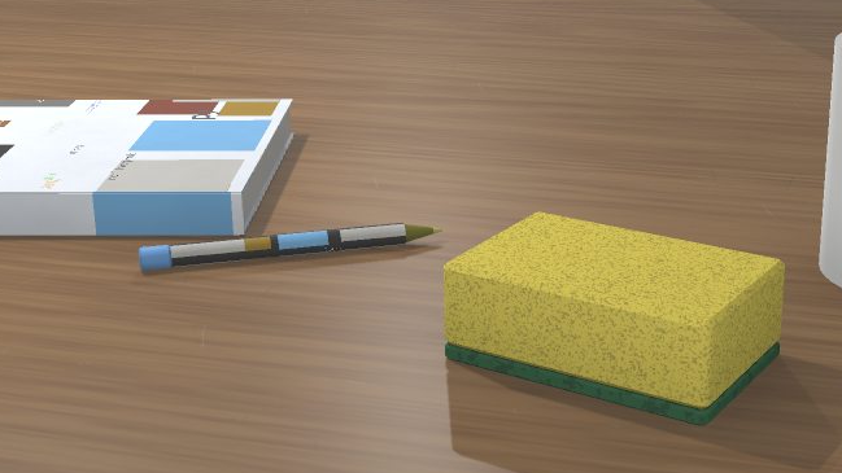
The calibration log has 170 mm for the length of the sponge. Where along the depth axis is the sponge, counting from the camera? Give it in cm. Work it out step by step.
Actual span: about 17.0 cm (your figure)
Endpoints: (444, 283), (779, 350)
Span in pixels = sqrt((779 - 444)^2 + (350 - 283)^2) = 342 px
Focal length: about 1460 px
Depth = focal length * actual span / span in pixels = 1460 * 17.0 / 342 = 72.6 cm
